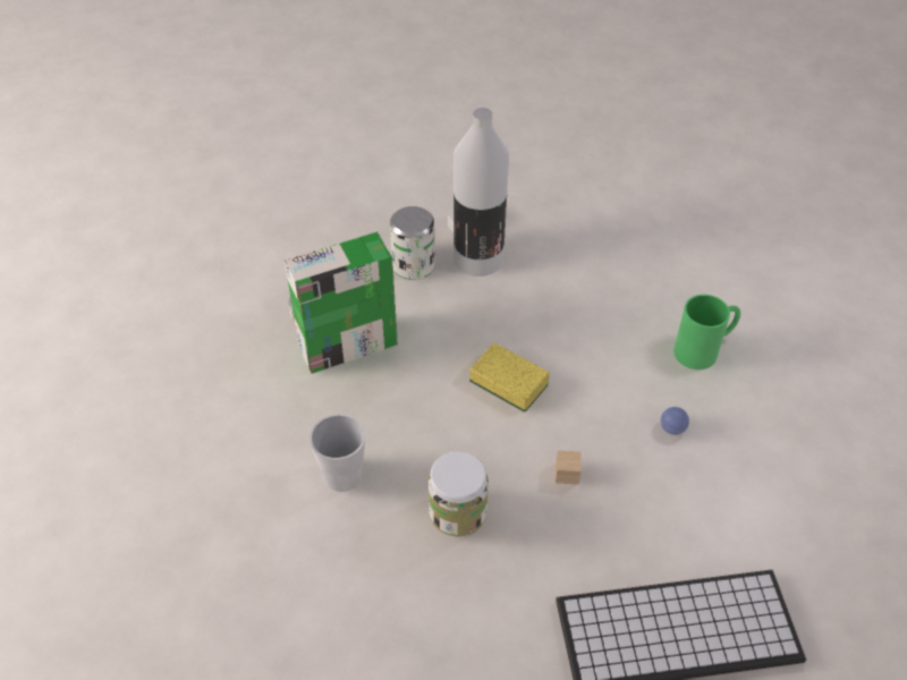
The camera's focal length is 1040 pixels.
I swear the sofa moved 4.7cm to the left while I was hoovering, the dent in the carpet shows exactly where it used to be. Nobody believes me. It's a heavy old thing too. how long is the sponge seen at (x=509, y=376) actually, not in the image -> About 11cm.
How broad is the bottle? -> About 8cm.
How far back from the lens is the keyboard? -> About 136cm.
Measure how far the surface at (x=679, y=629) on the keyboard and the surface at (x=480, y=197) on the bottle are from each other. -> About 72cm.
